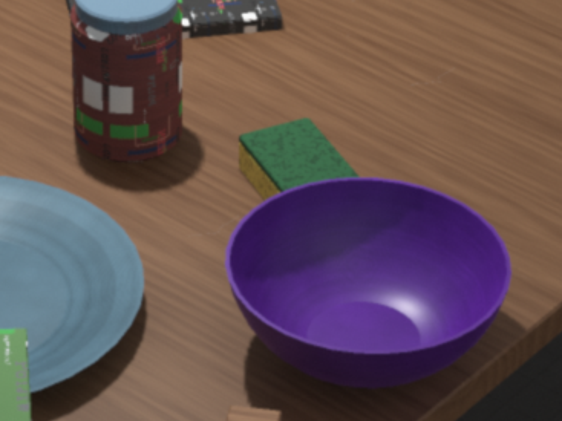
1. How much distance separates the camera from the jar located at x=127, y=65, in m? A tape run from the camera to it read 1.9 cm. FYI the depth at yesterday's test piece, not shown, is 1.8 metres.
Roughly 1.85 metres. The 1.9 cm figure must have the wrong number or unit.
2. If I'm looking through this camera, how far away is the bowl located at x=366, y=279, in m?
1.78 metres
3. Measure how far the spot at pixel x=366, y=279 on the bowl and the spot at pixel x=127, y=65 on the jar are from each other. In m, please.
0.25 metres
